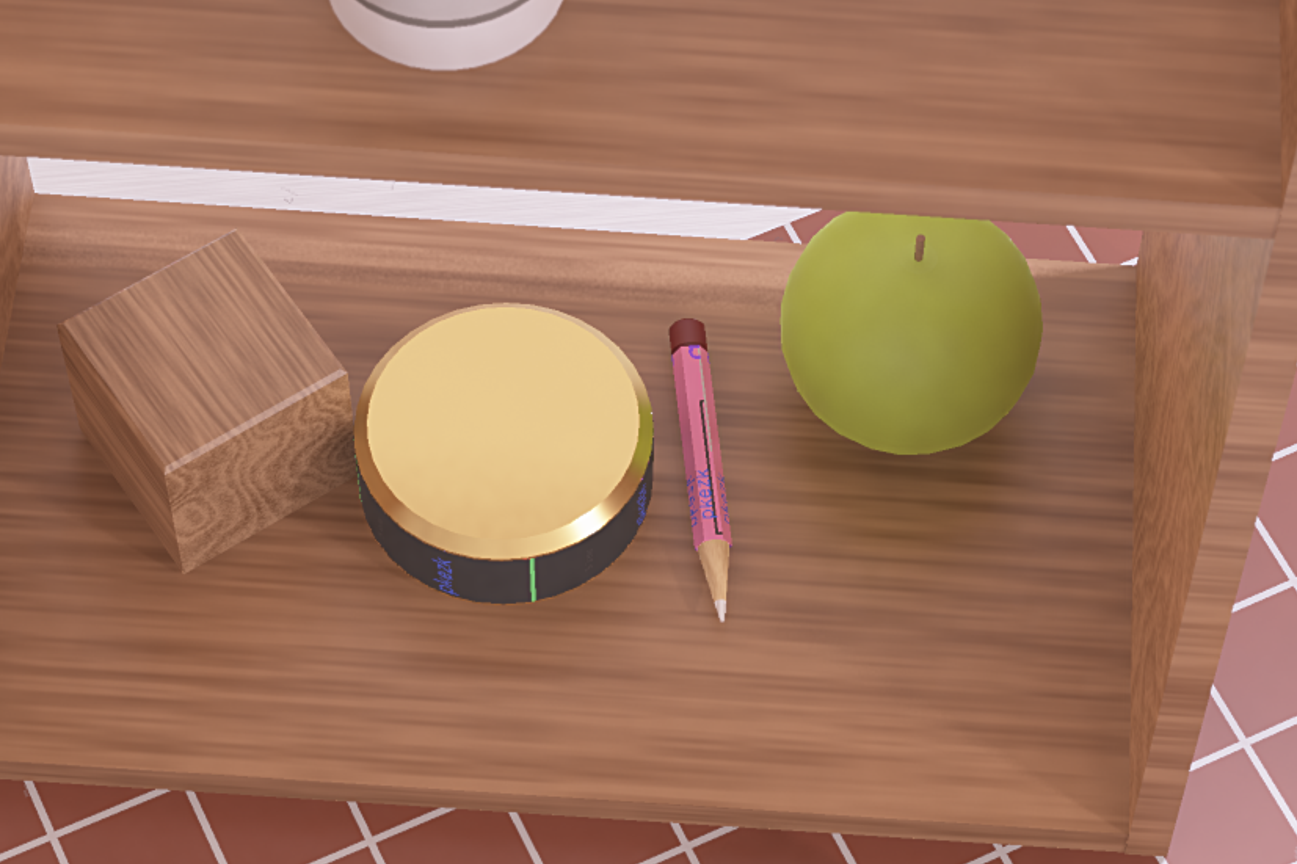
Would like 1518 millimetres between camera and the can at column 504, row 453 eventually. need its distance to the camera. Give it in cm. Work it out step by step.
Physical size ≈ 8.4 cm
Endpoints: (355, 453), (653, 453)
Apparent size = 653 - 355 = 298 px
Focal length ≈ 4010 px
Distance from the camera = focal length * physical size / apparent size = 4010 * 8.4 / 298 = 113.0 cm
